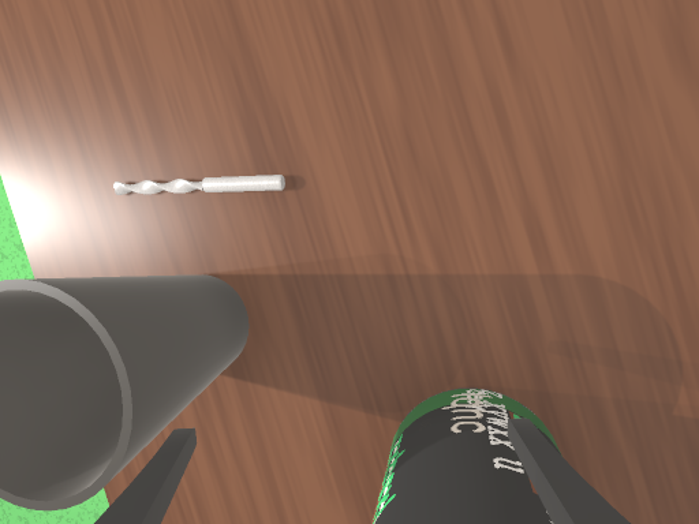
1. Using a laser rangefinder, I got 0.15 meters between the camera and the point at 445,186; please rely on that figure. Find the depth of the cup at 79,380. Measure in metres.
0.14 meters
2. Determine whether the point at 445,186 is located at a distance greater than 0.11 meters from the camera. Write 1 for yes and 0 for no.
1
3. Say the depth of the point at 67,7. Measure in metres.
0.17 meters
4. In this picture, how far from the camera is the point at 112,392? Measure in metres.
0.14 meters
